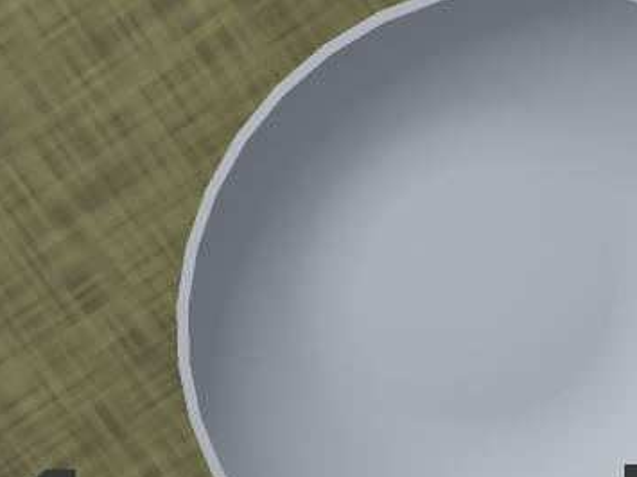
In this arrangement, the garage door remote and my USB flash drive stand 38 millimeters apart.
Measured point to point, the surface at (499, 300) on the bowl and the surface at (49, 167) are 142 millimeters apart.
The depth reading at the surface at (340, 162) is 278 millimeters.
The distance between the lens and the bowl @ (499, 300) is 298 millimeters.
